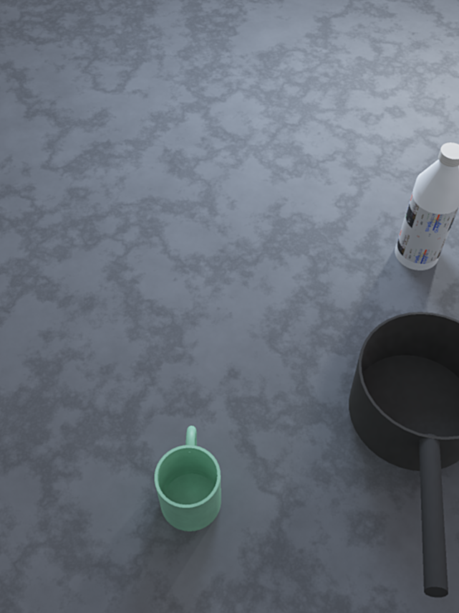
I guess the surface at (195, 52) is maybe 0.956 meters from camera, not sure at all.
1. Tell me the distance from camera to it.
around 1.287 meters
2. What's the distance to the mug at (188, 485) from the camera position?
around 0.776 meters
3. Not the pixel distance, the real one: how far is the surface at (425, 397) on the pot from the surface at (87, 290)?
around 0.485 meters
